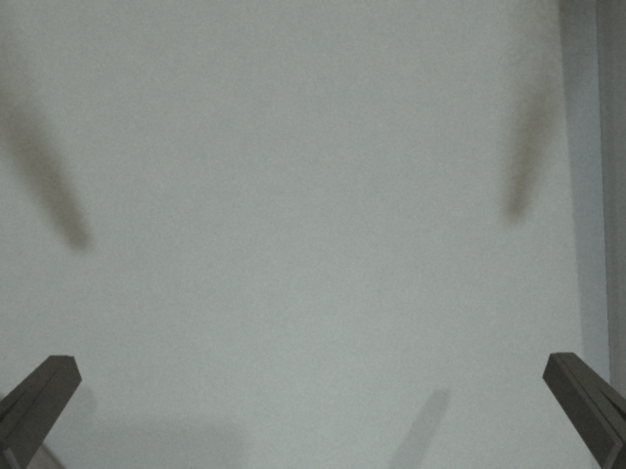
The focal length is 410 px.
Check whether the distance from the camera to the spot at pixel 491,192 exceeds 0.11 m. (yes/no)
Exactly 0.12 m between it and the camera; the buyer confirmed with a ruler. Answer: yes
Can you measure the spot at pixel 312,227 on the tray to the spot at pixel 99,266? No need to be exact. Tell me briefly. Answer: I get 0.06 m.
